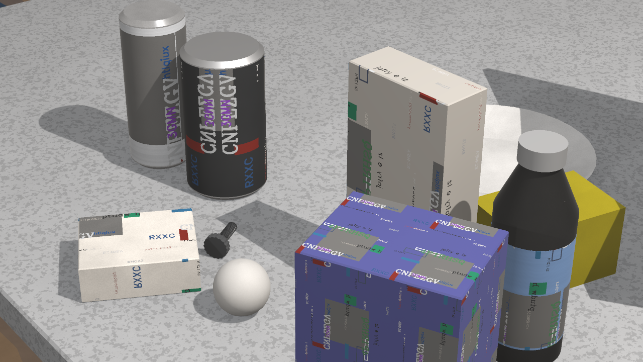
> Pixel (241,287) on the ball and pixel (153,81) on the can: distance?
about 0.233 m
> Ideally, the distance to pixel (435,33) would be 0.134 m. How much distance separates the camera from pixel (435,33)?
about 1.254 m
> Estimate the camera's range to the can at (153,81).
about 0.955 m
